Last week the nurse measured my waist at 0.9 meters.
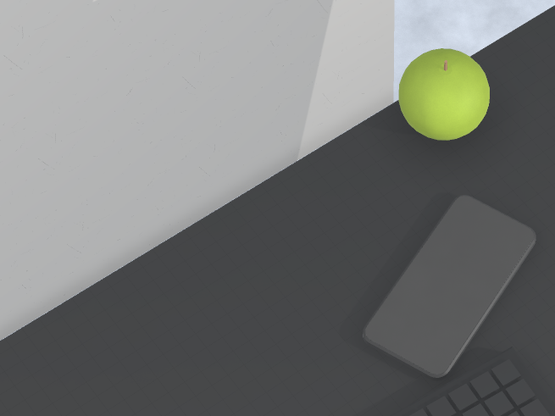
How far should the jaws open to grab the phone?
0.07 meters.
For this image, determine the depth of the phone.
1.27 meters.
